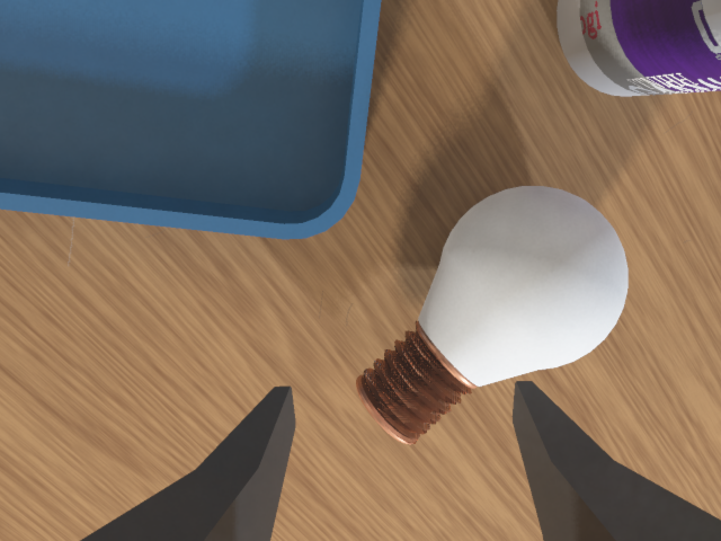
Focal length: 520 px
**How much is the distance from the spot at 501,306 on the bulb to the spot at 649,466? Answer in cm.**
It comes to 12.7 centimeters.

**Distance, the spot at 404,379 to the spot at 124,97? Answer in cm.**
About 10.7 centimeters.

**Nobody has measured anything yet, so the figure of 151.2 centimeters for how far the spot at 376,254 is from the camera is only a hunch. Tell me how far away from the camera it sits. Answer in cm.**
That's 16.5 centimeters.

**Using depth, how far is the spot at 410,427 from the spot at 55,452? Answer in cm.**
The distance is about 12 centimeters.

